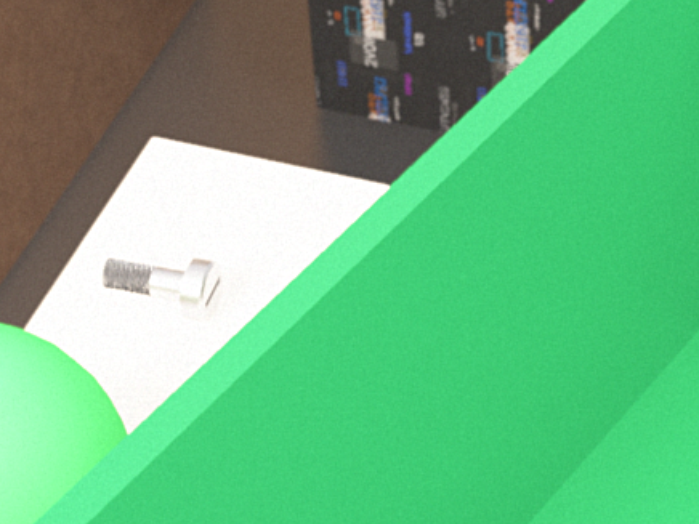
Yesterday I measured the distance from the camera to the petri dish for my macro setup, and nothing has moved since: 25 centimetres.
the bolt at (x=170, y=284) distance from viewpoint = 58 centimetres
